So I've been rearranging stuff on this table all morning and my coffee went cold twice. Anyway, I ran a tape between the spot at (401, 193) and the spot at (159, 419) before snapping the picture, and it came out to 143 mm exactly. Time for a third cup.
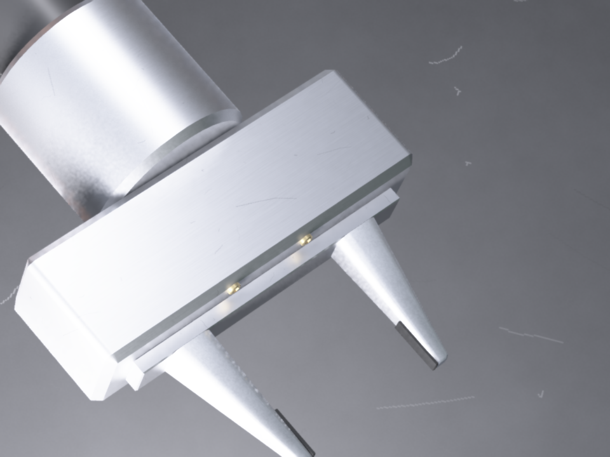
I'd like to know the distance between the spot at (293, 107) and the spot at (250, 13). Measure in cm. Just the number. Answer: 29.1
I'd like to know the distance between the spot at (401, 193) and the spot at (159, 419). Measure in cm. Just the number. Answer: 14.3
